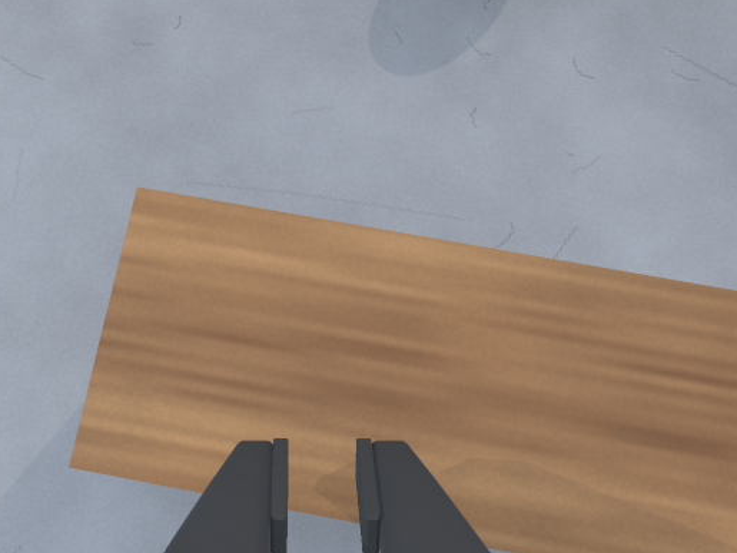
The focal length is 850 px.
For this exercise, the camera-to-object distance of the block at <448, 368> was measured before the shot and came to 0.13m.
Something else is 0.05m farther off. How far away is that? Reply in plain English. That comes to 0.18m.
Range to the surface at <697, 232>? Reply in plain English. It's 0.204m away.
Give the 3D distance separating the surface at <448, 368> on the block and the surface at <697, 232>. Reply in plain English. I get 0.1m.
